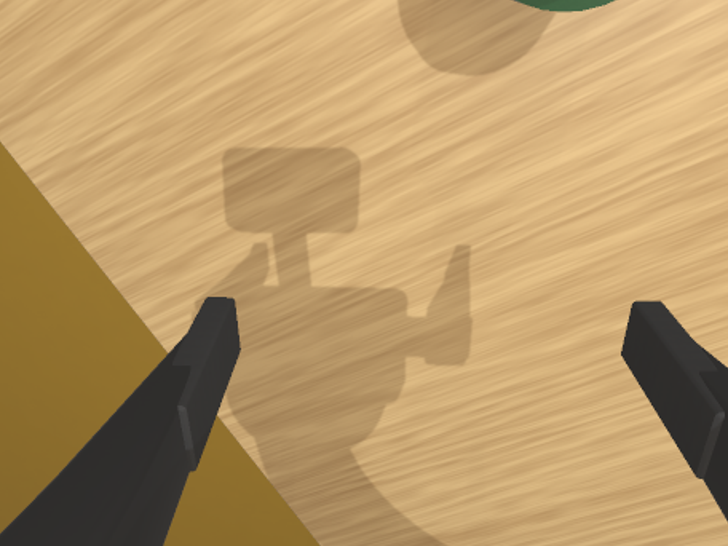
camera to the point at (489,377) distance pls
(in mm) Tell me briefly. Approximately 301mm.
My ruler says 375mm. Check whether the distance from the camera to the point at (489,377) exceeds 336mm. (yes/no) Yes
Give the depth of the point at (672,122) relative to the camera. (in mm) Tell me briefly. That's 286mm.
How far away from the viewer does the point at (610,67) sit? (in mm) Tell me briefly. The depth is 276mm.
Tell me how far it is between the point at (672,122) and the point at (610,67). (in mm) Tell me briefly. Straight line: 44mm.
